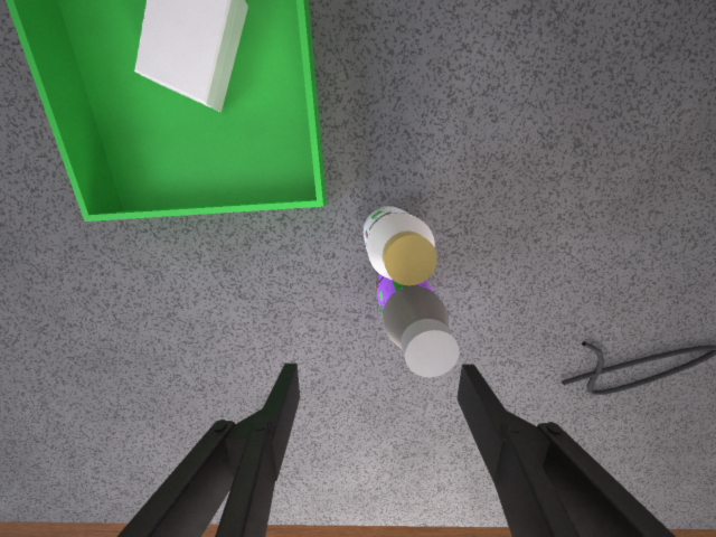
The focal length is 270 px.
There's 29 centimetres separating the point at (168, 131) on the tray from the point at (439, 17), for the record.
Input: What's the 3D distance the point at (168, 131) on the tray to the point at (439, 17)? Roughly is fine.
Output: According to the information above, 29 centimetres.
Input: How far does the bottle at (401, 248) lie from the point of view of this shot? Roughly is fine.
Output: The depth is 20 centimetres.
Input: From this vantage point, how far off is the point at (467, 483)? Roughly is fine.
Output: 45 centimetres from the camera.
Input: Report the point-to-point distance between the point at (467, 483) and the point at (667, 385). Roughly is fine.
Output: It comes to 33 centimetres.
